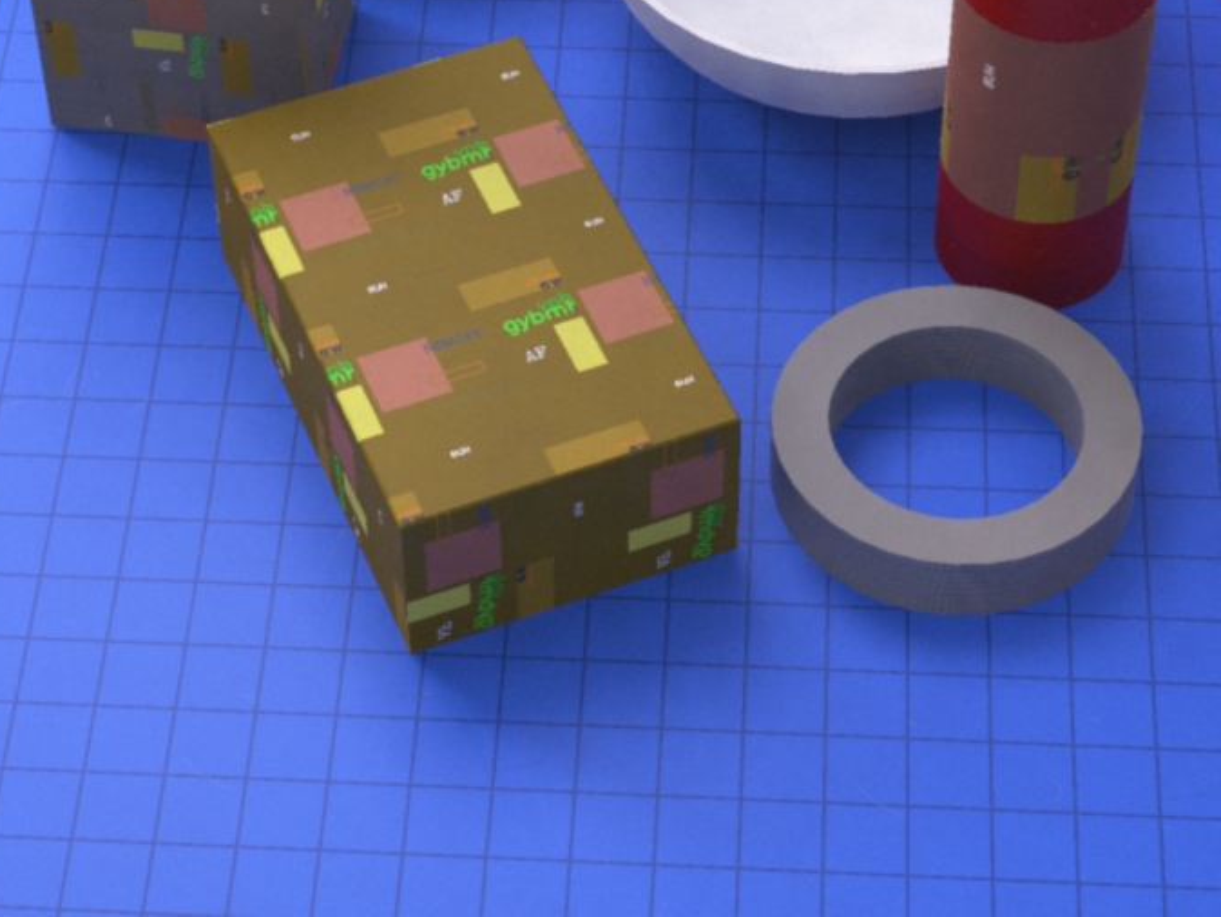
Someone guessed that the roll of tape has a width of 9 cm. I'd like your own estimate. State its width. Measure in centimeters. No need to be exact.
11 cm wide.
